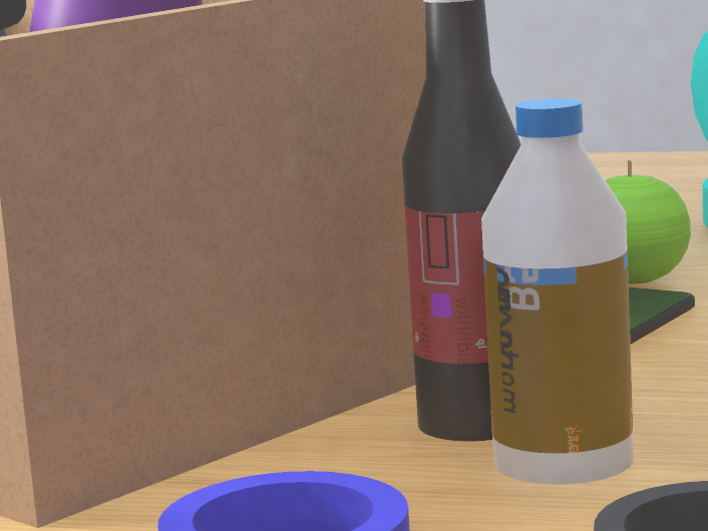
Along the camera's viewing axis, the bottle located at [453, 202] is 93 centimeters out.
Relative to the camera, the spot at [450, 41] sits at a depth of 92 centimeters.
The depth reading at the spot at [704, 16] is 519 centimeters.
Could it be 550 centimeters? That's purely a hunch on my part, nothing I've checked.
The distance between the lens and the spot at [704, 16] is 519 centimeters.
